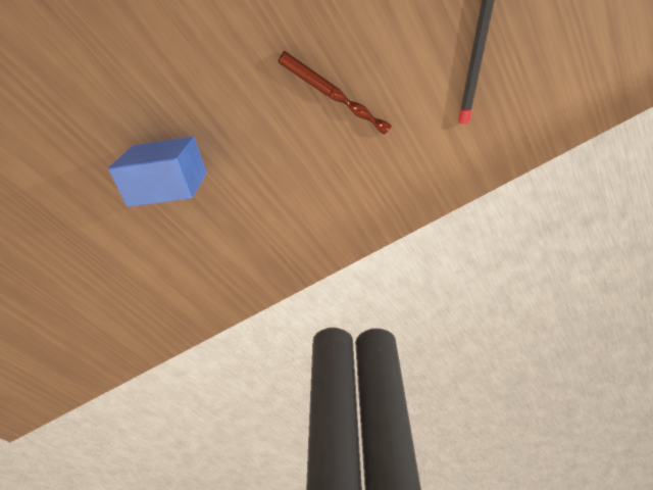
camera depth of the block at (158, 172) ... 30.9 cm
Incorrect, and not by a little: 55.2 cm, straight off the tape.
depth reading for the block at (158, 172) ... 55.2 cm
